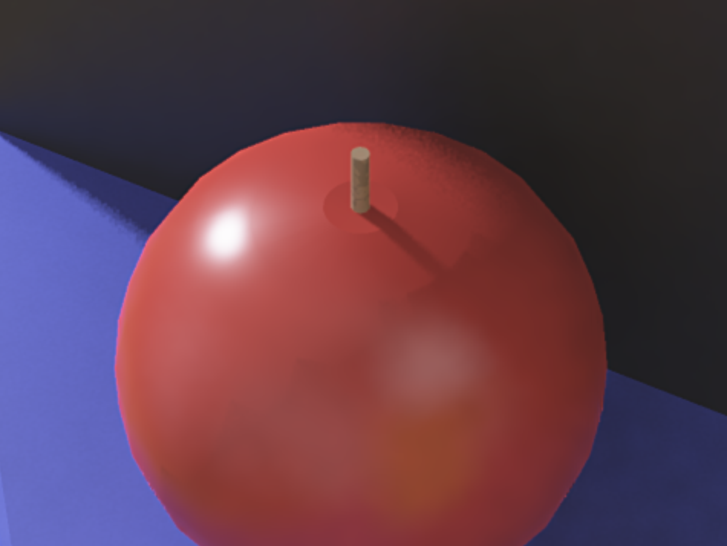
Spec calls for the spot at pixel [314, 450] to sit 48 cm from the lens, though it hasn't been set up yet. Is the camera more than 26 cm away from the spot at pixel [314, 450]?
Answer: Yes.
